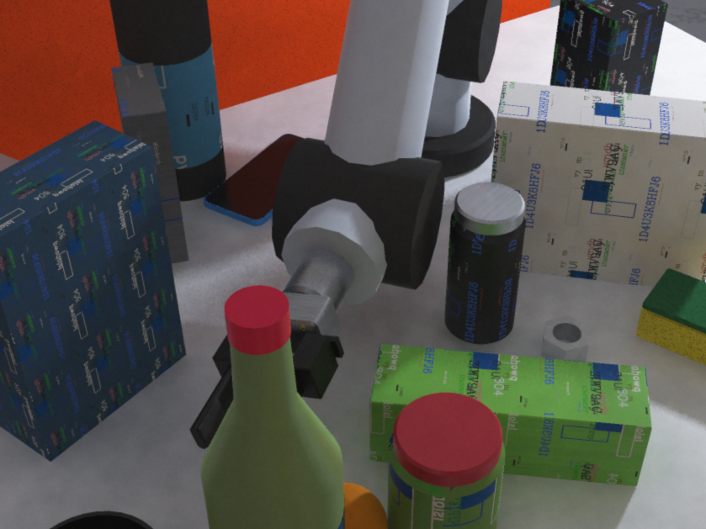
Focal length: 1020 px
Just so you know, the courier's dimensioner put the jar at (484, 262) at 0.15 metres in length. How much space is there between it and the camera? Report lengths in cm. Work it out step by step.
Actual span = 15.0 cm (as stated)
Edge pixels: (480, 343), (490, 182)
Span in pixels = √((490 − 480)² + (343 − 182)²) = 161 px
Depth = focal length × actual span ÷ span in pixels = 1020 × 15.0 ÷ 161 = 95.0 cm
